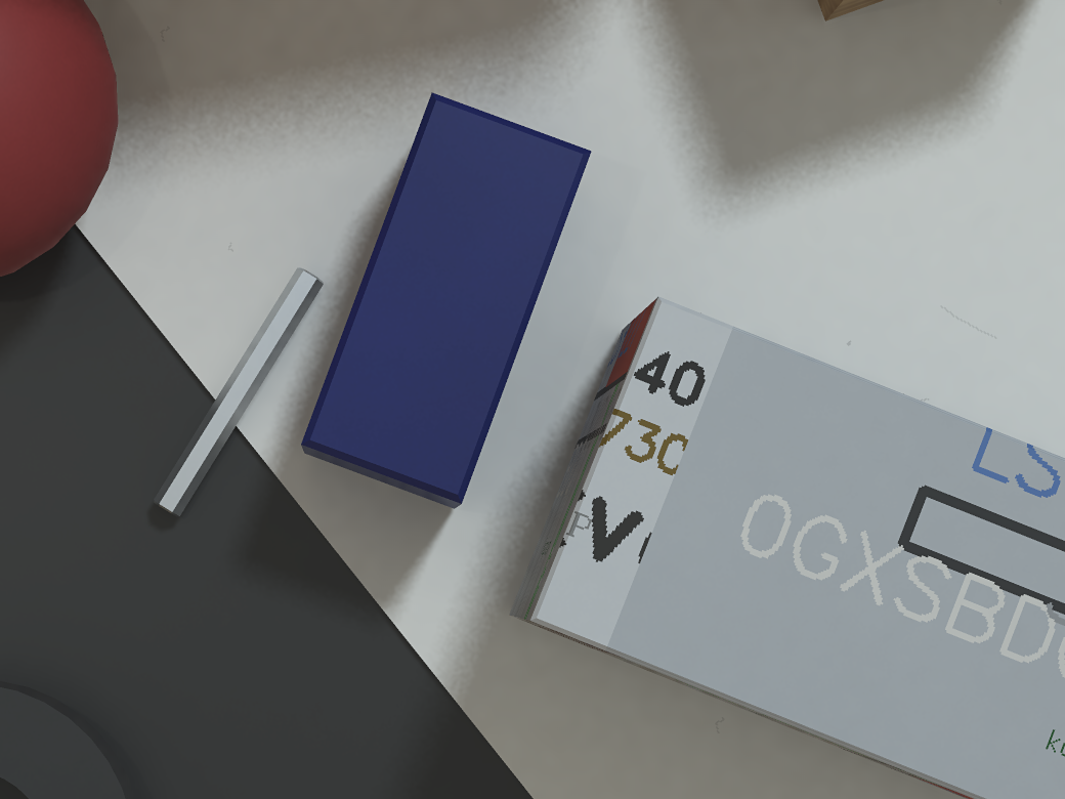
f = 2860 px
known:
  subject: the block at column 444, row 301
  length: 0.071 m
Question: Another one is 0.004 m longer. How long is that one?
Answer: 0.075 m.

